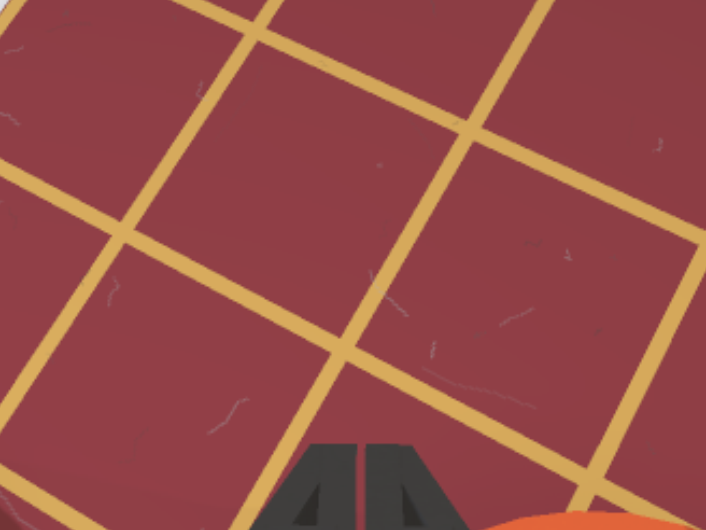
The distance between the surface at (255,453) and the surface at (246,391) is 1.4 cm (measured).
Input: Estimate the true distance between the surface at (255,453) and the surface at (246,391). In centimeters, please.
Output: 1.4 cm
